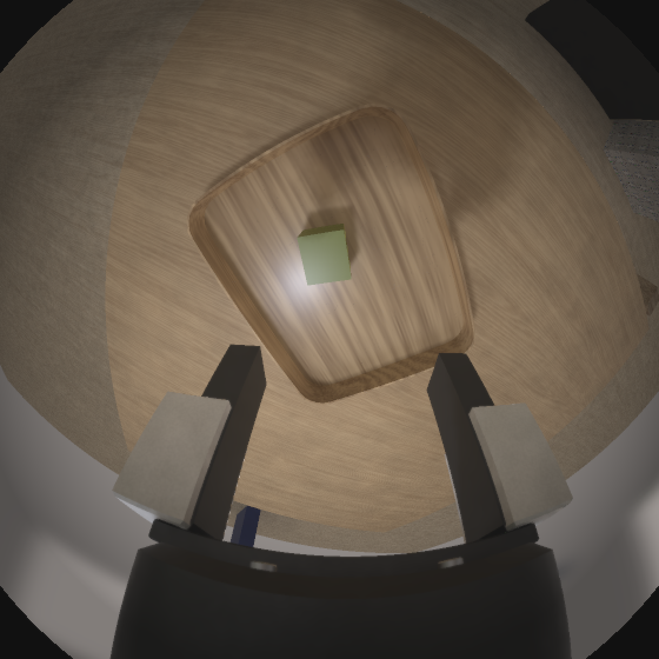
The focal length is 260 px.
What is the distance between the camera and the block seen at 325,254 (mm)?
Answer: The camera sees the block seen at 325,254 at a depth of 179 mm.
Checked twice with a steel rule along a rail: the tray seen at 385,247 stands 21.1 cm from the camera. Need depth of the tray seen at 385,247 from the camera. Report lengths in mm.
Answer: The distance from the camera to the tray seen at 385,247 is 211 mm.
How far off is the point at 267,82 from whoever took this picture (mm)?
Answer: The point at 267,82 is at a depth of 139 mm.
